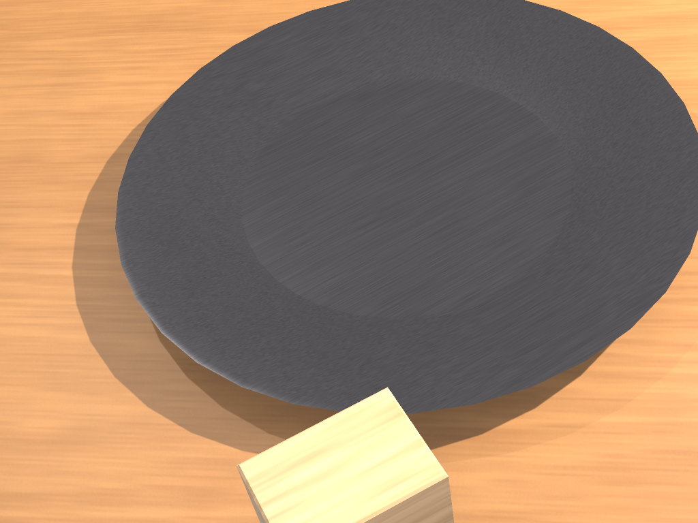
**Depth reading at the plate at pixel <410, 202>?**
480 mm

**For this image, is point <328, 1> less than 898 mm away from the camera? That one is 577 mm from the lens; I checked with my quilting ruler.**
yes

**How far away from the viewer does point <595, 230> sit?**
435 mm

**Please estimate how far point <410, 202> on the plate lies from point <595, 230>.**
81 mm

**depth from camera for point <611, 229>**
432 mm

